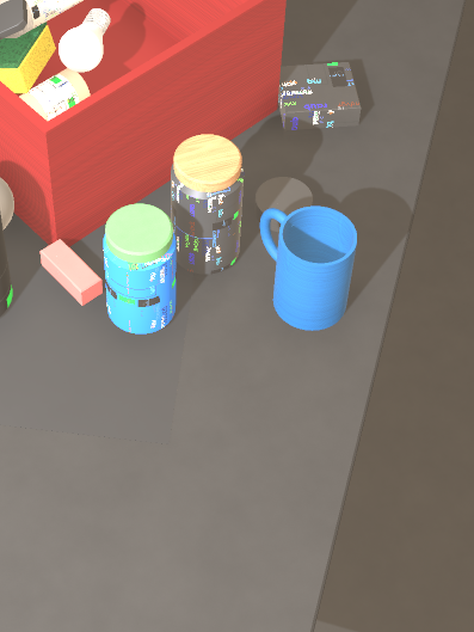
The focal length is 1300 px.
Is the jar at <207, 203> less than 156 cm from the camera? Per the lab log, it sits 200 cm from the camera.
No
